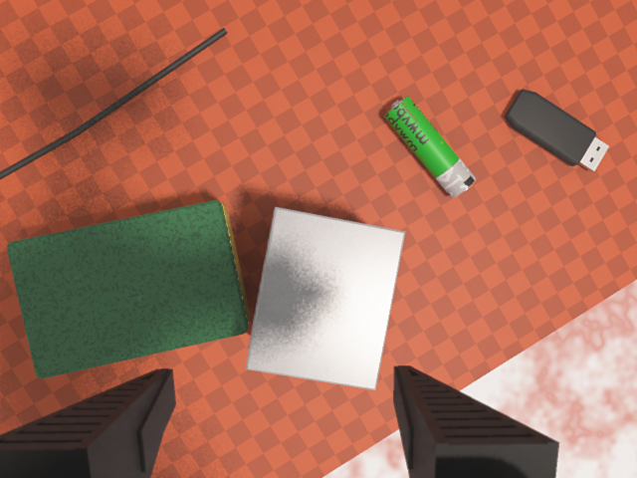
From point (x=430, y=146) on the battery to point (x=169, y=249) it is 4.9 in.
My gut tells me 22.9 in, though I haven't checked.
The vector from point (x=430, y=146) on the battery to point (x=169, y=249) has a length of 4.9 in.
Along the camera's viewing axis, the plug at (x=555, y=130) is 11.1 in out.
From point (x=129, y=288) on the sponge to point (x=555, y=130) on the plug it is 8.1 in.
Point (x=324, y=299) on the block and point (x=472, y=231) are 4.1 in apart.
